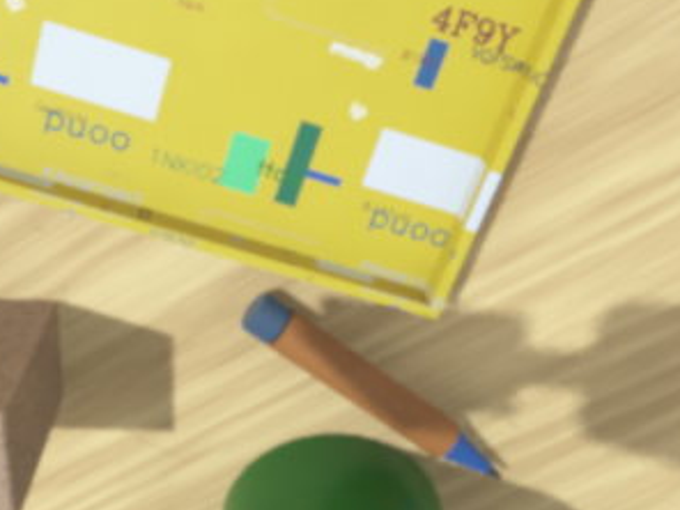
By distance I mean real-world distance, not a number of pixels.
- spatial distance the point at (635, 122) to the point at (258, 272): 0.11 metres
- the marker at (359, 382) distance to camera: 0.27 metres
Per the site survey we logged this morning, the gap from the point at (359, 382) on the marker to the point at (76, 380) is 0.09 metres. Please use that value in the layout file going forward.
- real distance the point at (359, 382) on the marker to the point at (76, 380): 0.09 metres
